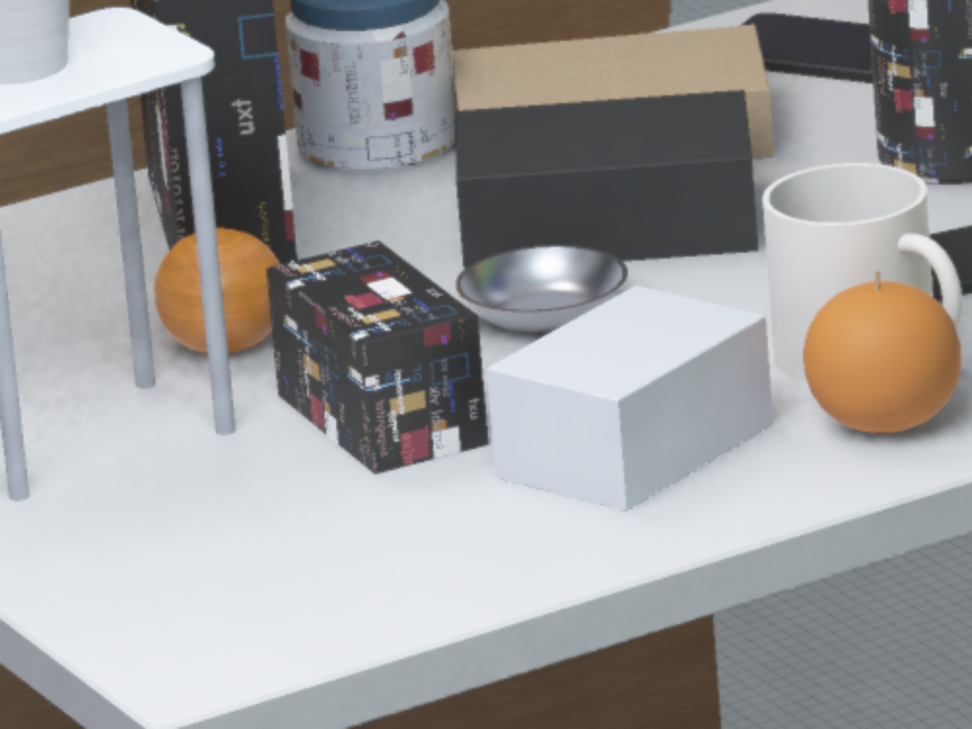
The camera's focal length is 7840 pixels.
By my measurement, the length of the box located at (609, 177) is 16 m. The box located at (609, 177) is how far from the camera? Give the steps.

16 m can't be right, so I'll go by the picture.
Real size ≈ 15.5 cm
Edges: (458, 192), (751, 170)
Size in pixels = √((751 − 458)² + (192 − 170)²) = 294 px
Depth = focal length × real size ÷ size in pixels = 7840 × 15.5 ÷ 294 = 413.3 cm
